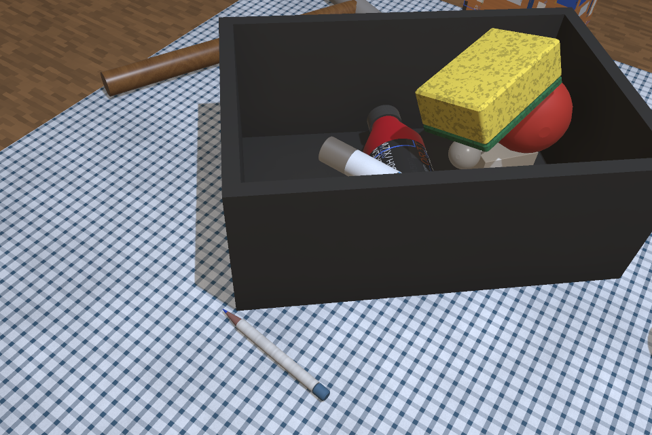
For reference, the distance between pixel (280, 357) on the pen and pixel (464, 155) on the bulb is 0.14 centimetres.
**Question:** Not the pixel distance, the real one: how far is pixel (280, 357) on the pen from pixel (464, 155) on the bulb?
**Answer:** I think there's been a mix-up: it looks like 20.9 centimetres, not 0.14 centimetres.

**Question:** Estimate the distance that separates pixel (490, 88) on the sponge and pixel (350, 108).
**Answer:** 17 centimetres

